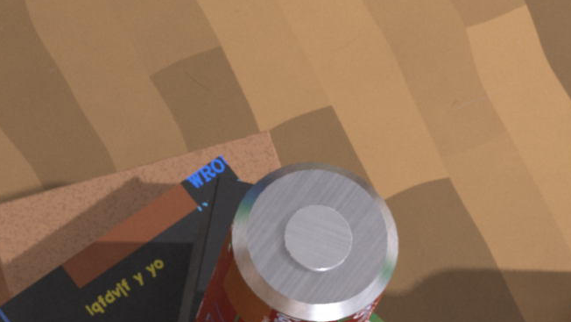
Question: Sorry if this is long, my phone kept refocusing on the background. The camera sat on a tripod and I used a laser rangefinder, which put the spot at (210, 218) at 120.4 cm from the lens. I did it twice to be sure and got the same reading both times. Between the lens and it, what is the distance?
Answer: 120.4 cm.

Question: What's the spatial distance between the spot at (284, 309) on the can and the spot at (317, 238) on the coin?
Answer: 2.5 cm.

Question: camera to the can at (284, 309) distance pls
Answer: 105.7 cm.

